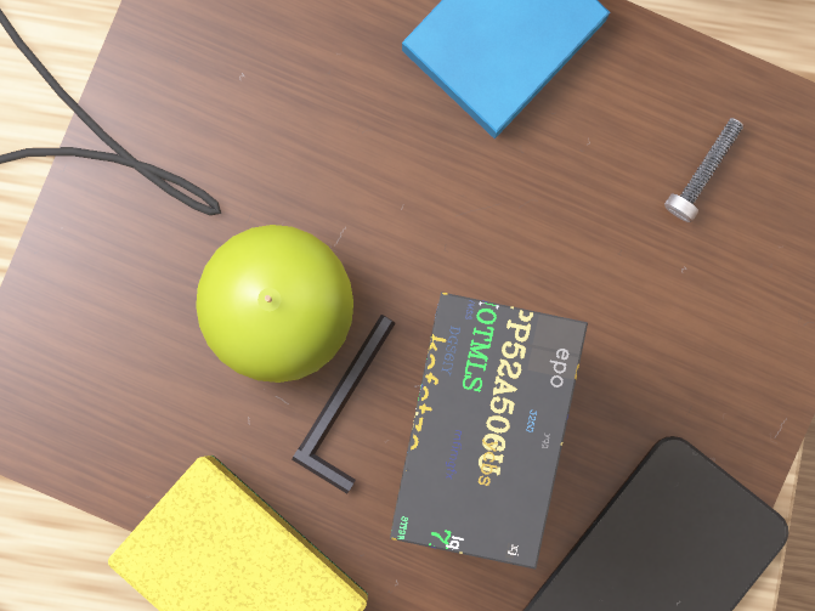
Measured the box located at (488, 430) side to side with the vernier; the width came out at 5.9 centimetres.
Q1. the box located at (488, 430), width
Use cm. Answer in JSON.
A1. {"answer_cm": 5.9}

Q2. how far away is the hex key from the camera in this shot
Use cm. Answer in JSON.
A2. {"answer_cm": 81.7}

